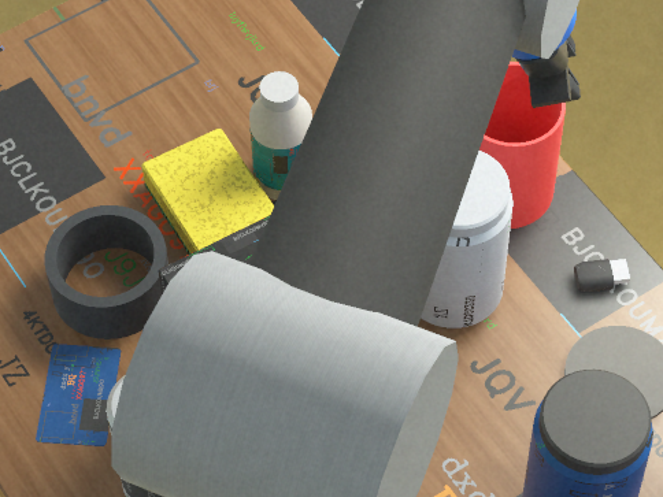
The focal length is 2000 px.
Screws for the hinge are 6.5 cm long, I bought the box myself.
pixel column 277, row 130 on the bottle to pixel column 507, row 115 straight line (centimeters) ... 19.5
